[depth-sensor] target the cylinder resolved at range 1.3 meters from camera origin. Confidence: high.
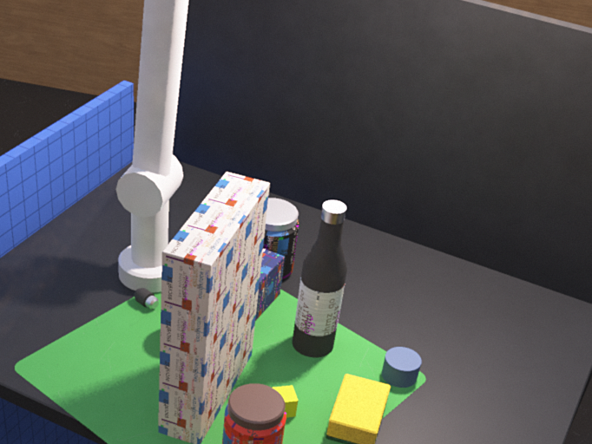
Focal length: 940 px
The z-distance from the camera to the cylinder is 1.3 meters.
